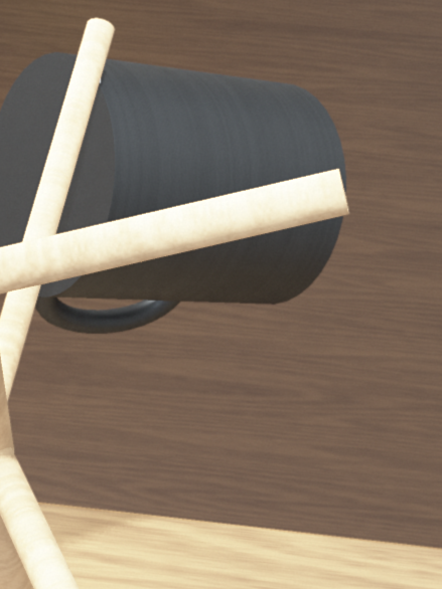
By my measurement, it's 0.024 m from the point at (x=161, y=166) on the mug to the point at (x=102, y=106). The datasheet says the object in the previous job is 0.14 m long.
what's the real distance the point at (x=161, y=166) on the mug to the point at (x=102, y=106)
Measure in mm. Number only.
24

